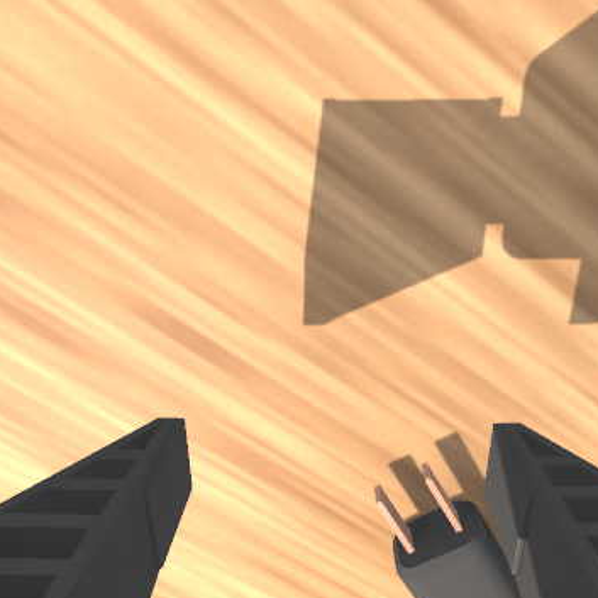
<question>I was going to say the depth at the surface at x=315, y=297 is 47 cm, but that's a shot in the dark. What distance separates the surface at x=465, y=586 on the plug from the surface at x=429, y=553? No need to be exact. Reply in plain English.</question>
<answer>A string stretched from the surface at x=465, y=586 on the plug to the surface at x=429, y=553 would measure 1 cm.</answer>
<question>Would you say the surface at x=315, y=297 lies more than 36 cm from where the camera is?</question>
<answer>No.</answer>
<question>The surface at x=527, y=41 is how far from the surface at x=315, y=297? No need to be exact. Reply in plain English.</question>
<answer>In the real scene, the surface at x=315, y=297 and the surface at x=527, y=41 are separated by 7 cm, point to point.</answer>
